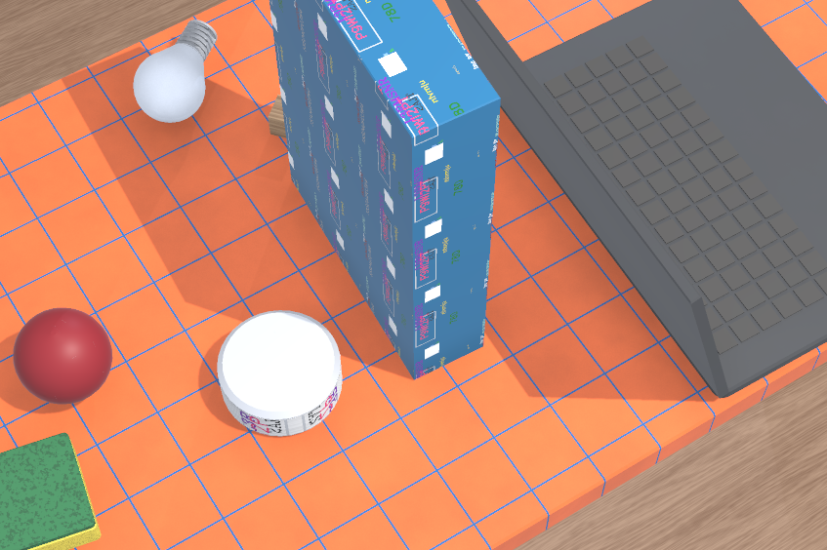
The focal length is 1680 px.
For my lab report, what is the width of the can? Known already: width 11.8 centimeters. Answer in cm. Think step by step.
Physical span = 11.8 cm (from the question)
No estimate is needed, so the answer is 11.8 cm.
